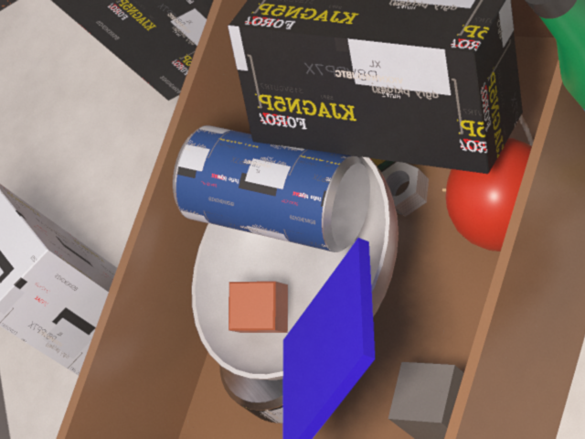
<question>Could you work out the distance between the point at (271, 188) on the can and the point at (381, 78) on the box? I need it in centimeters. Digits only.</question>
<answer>11</answer>
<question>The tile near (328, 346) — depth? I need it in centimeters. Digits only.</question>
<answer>130</answer>
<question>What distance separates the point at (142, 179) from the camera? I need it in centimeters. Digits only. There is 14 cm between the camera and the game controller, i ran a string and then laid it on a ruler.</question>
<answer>163</answer>
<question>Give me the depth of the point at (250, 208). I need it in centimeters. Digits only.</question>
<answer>139</answer>
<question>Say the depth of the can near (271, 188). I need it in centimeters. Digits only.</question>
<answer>138</answer>
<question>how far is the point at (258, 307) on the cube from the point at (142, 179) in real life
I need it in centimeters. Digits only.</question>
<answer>26</answer>
